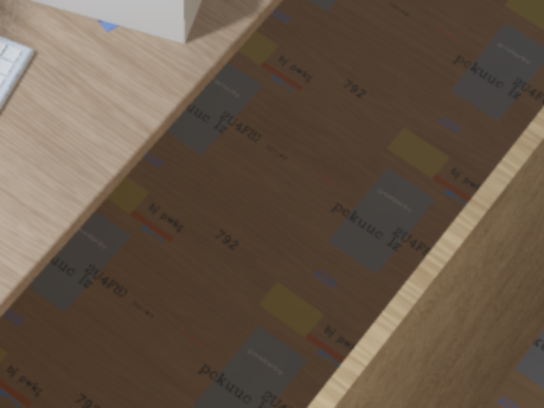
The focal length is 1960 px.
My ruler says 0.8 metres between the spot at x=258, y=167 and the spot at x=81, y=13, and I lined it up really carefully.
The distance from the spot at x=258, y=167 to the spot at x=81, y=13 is 0.8 metres.
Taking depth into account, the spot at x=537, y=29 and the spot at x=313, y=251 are 0.49 metres apart.
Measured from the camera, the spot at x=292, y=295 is 2.64 metres away.
